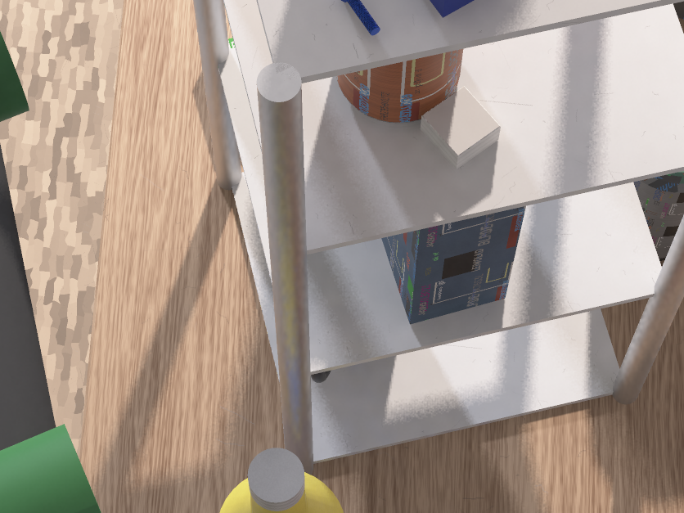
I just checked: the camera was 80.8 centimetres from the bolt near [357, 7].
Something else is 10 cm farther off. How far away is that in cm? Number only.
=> 90.8
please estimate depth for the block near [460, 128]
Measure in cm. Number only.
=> 98.2
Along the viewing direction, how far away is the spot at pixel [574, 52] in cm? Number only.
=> 101.8
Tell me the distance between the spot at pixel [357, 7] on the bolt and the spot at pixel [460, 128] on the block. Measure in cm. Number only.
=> 18.6
